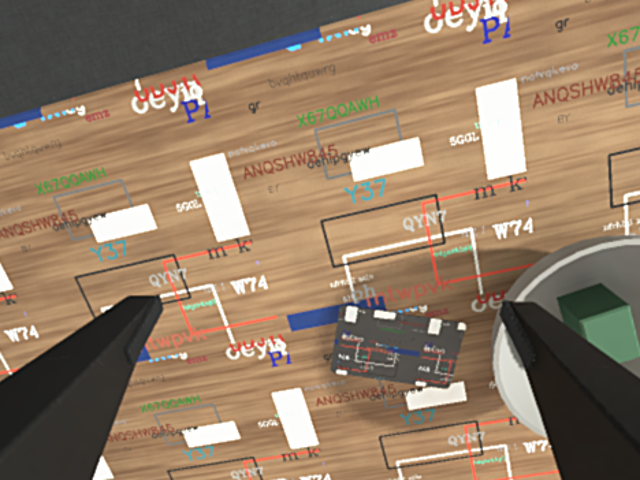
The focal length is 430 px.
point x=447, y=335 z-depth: 287 mm
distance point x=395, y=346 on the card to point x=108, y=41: 1087 mm
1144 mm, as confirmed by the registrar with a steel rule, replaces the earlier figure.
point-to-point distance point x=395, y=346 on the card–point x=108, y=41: 1144 mm
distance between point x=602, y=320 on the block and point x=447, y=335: 96 mm
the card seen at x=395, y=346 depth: 308 mm
